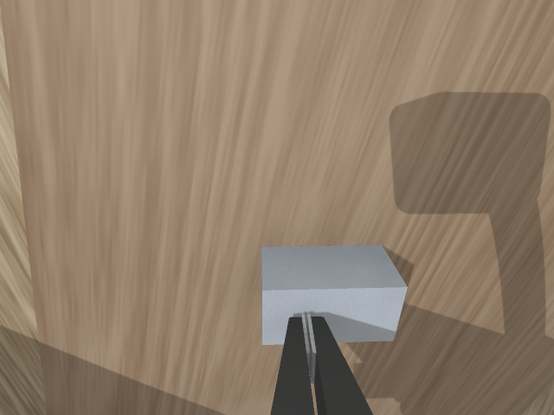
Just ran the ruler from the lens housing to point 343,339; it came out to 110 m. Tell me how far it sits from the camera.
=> It looks closer to 113 mm, so I'd double-check that 110 m.
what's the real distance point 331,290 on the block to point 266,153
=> 48 mm.
